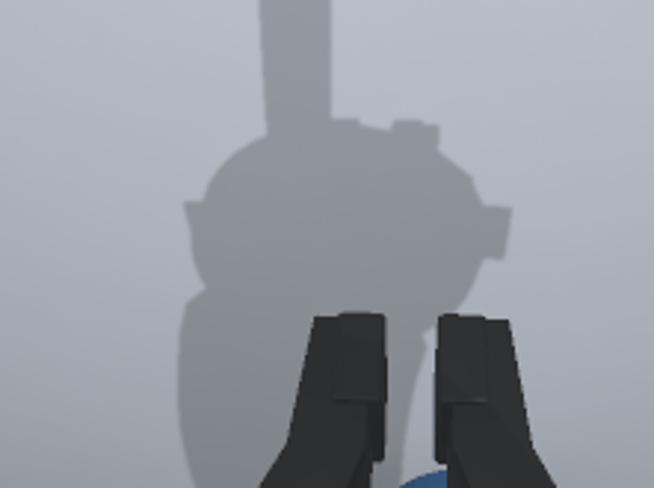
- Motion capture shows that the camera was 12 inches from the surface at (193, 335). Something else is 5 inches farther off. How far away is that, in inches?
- 17 inches
